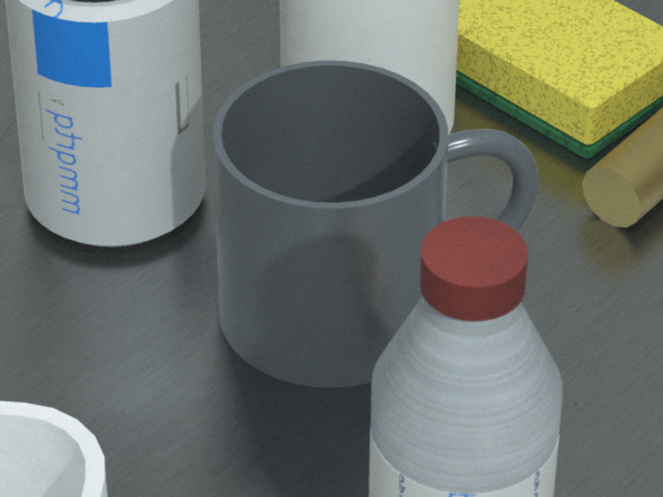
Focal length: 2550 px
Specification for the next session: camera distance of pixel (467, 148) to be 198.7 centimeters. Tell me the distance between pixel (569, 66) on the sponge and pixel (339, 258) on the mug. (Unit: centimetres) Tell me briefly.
Somewhere around 18.2 centimeters.
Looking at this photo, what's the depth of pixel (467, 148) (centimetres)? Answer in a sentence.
I'd estimate 90.6 centimeters.
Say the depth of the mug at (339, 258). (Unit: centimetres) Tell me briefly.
87.7 centimeters, roughly.
